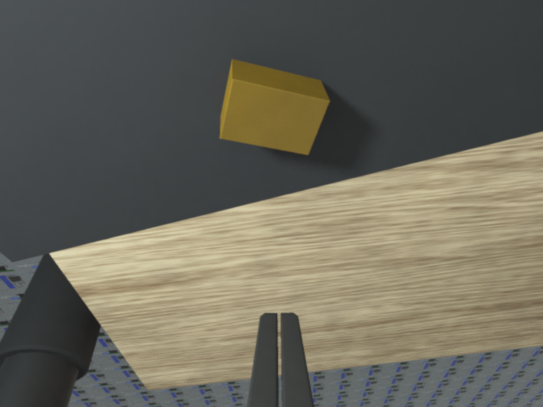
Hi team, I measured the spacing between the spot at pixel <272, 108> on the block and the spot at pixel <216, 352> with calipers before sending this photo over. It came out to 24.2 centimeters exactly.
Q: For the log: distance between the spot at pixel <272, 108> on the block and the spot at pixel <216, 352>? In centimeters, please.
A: 24.2 centimeters
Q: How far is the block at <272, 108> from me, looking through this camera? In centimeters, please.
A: 14.3 centimeters
